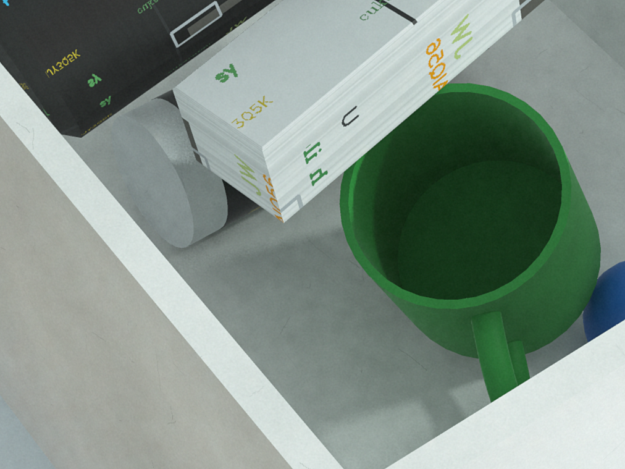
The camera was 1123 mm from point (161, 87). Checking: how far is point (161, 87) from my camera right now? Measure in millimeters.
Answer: 1123
